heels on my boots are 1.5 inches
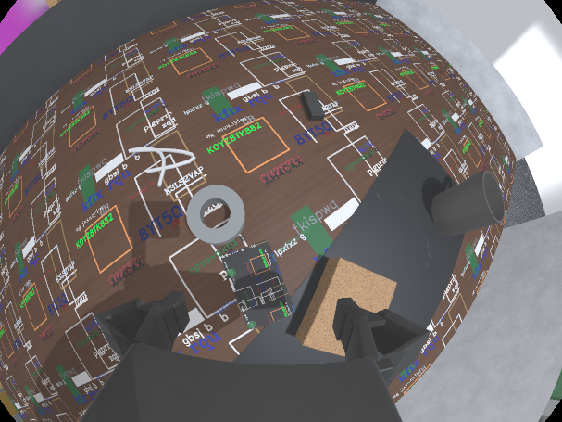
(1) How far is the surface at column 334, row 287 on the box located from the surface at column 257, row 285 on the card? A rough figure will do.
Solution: That's roughly 3 inches.
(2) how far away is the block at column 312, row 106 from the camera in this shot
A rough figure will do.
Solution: The camera is 10 inches from the block at column 312, row 106.
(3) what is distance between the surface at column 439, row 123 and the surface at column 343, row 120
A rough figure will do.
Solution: 10 inches
